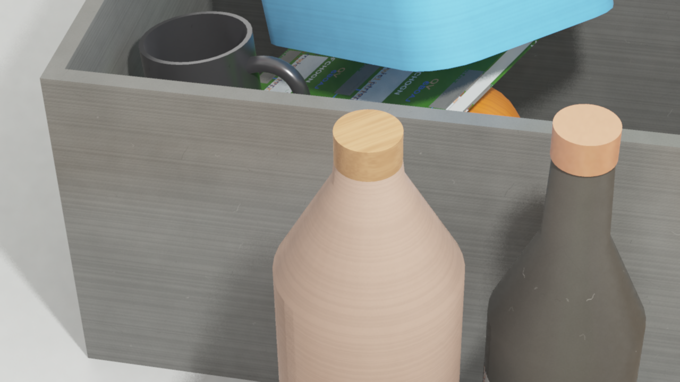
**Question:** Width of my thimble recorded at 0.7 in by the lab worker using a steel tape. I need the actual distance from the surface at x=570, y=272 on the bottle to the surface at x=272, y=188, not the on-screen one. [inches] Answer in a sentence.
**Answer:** The straight-line distance between the surface at x=570, y=272 on the bottle and the surface at x=272, y=188 is 8.5 in.

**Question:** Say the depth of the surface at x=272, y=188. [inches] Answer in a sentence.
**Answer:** The depth of the surface at x=272, y=188 is 33.9 in.

